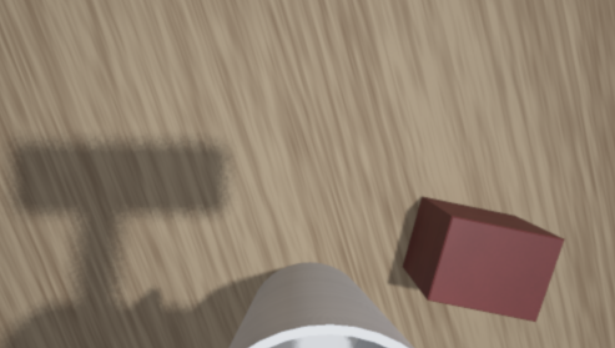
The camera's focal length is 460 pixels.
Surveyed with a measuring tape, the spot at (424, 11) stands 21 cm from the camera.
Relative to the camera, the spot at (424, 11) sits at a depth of 21 cm.
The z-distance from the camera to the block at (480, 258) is 18.6 cm.
